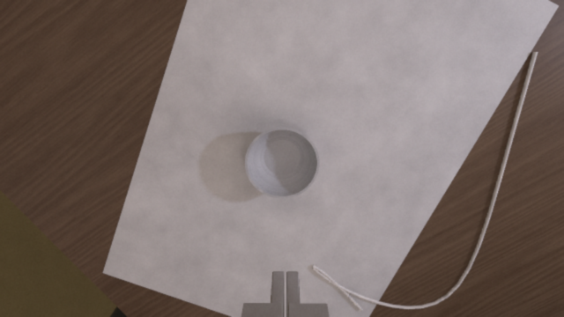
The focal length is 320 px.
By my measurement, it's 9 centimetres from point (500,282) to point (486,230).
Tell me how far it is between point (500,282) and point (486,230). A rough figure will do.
9 centimetres

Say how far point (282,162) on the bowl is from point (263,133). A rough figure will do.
5 centimetres

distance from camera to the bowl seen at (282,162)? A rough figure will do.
40 centimetres

